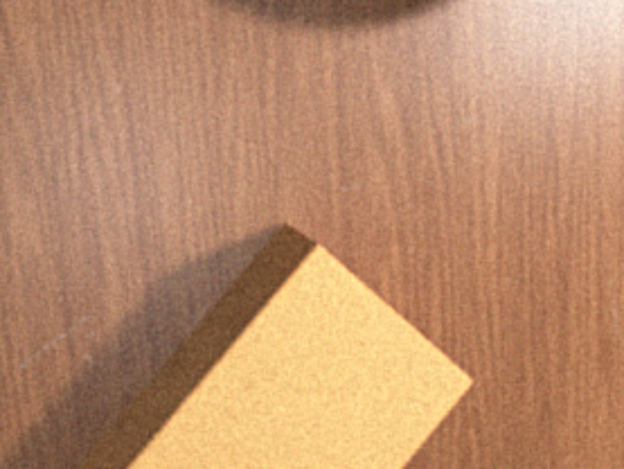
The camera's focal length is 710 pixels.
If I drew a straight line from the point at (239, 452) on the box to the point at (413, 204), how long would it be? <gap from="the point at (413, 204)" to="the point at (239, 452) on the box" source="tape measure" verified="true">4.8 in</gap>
4.8 in

